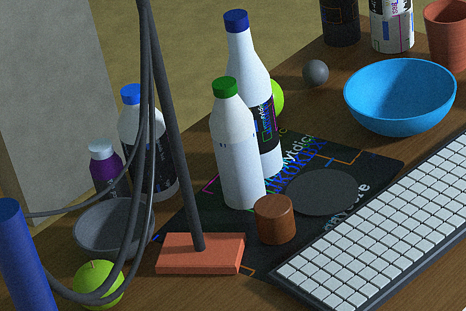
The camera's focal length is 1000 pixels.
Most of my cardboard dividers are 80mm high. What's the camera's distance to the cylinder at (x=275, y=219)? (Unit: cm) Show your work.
True size ≈ 4.6 cm
Endpoints: (256, 222), (293, 216)
Apparent size = √((293 - 256)² + (222 - 216)²) = 37 px
Distance = focal length · true size / apparent size = 1000 · 4.6 / 37 = 124.3 cm
